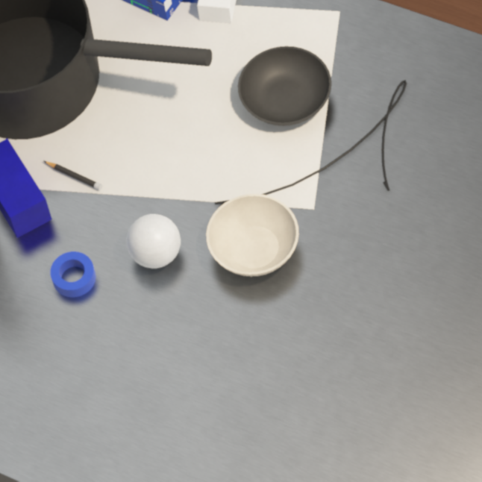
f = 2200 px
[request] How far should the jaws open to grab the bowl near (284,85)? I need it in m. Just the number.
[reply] 0.12
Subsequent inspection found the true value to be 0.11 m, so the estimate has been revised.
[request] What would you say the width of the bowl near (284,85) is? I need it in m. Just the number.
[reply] 0.11
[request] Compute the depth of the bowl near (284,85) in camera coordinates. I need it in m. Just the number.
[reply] 2.64
